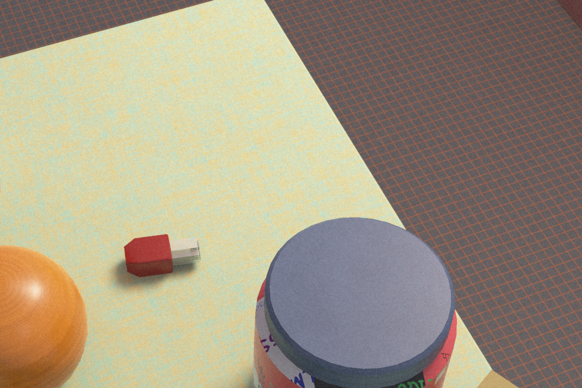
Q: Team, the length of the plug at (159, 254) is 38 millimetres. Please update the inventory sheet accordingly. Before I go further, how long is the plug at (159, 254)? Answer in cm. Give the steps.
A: Real size: about 3.8 cm (from the question)
So the length is 3.8 cm.
